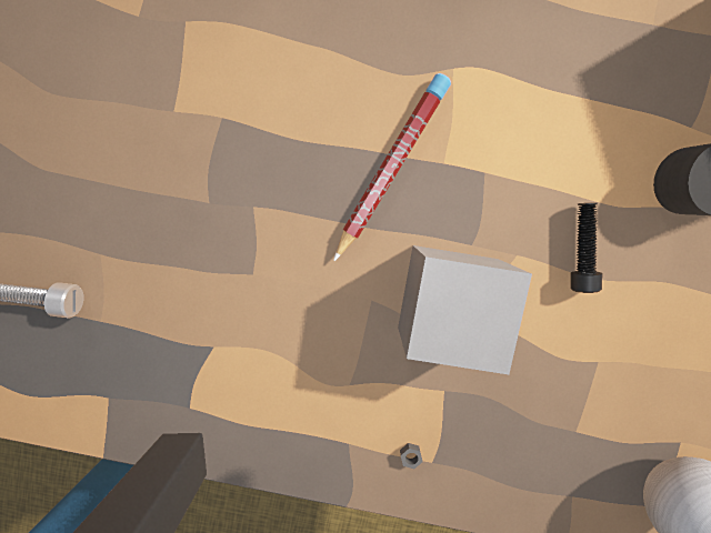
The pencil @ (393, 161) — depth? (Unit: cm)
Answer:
~18 centimetres
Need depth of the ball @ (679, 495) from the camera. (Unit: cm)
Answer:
~17.9 centimetres
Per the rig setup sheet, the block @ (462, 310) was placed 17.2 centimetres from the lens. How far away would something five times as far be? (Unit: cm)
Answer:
86 centimetres
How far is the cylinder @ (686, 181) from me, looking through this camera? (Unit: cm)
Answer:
~18.4 centimetres
